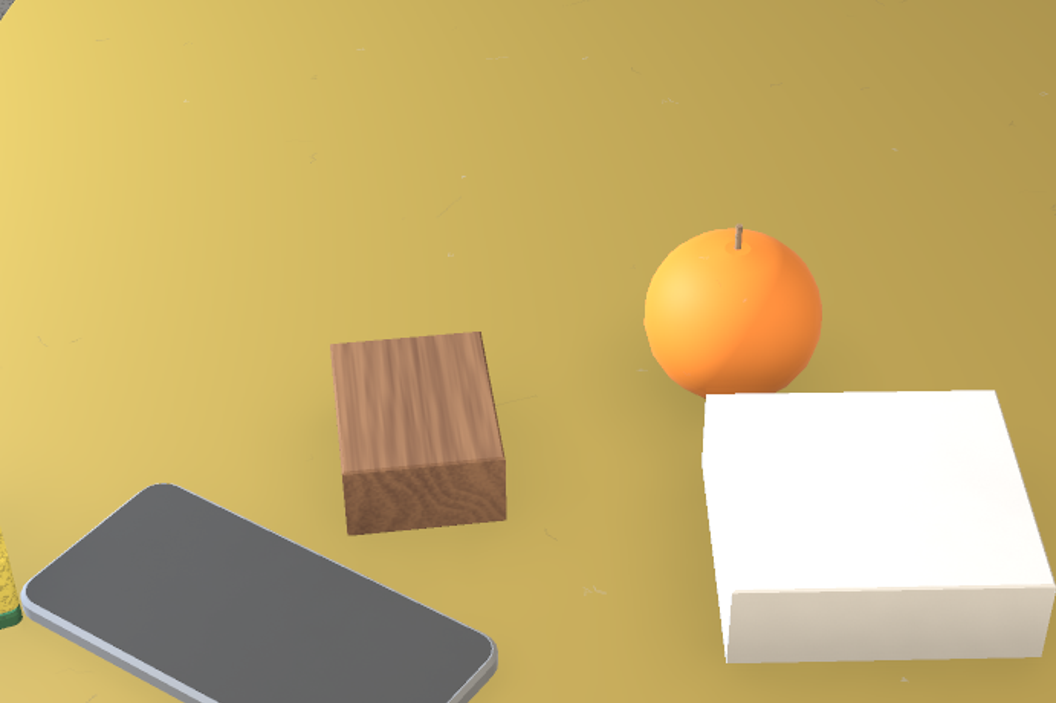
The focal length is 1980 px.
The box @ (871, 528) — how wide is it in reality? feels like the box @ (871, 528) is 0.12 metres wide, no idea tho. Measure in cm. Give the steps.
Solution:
Distance ≈ 66.9 cm
Edges: (711, 529), (1035, 522)
Apparent size = √((1035 − 711)² + (529 − 522)²) = 324 px
Physical size = distance × apparent size ÷ focal length = 66.9 × 324 ÷ 1980 = 10.9 cm
